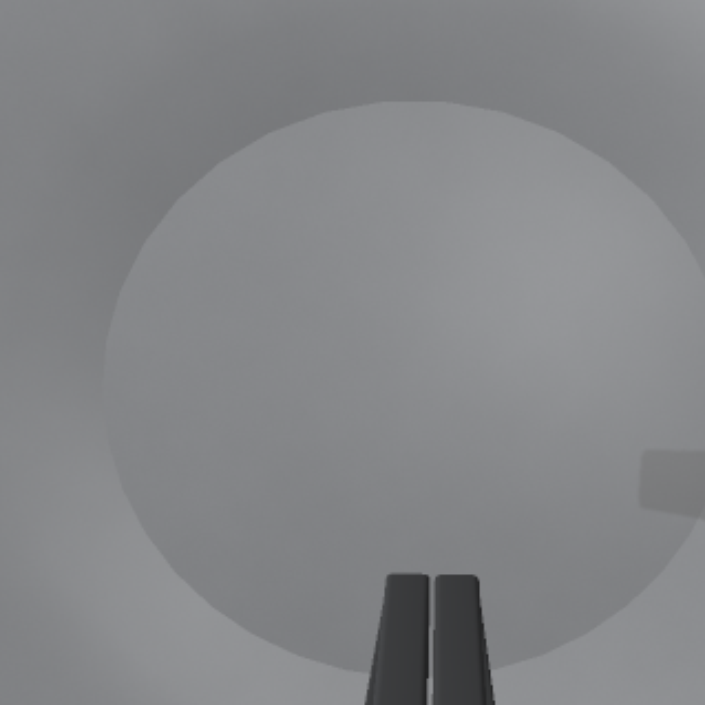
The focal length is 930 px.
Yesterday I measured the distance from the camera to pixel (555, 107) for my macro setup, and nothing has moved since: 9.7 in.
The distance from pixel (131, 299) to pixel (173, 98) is 2.5 in.
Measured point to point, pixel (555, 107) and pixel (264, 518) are 6.2 in apart.
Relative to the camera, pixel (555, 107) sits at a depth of 9.7 in.
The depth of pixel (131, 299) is 11.1 in.
